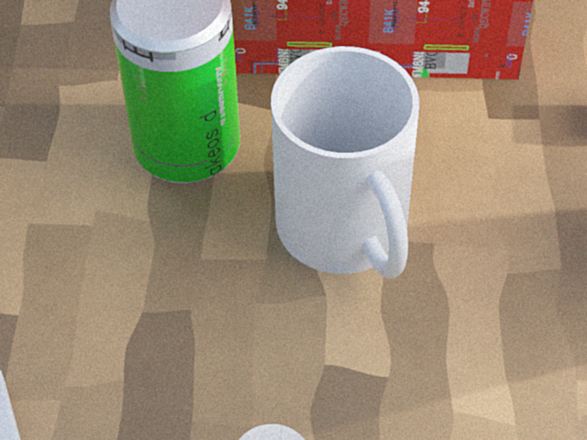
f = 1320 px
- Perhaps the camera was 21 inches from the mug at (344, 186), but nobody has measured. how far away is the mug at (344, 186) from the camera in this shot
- roughly 27.2 inches
